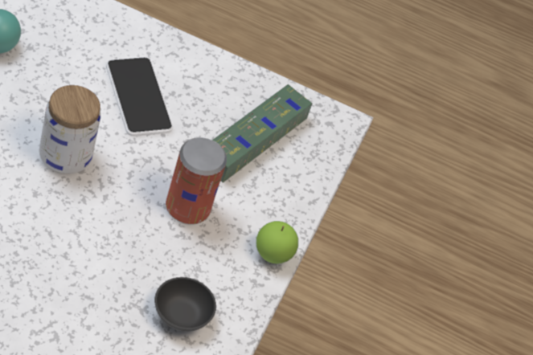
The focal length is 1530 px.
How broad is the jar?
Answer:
8 cm
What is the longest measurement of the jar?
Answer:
13 cm
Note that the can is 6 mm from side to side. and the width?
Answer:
It looks closer to 6 cm, so I'd double-check that 6 mm.
